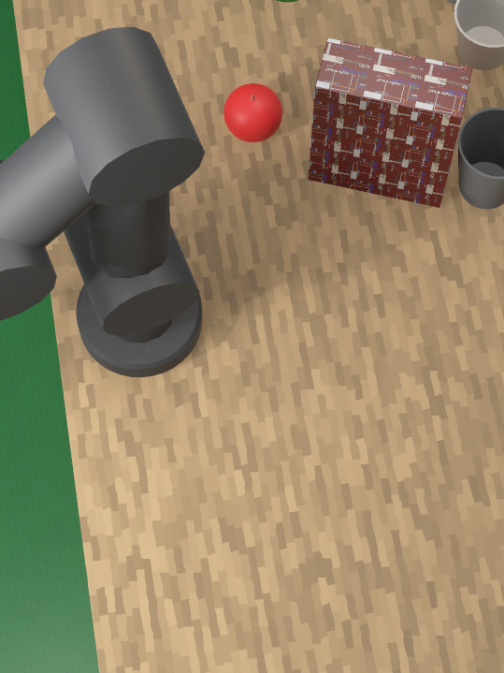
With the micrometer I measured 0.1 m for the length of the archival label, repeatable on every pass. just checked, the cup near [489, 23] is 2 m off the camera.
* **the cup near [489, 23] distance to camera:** 2 m
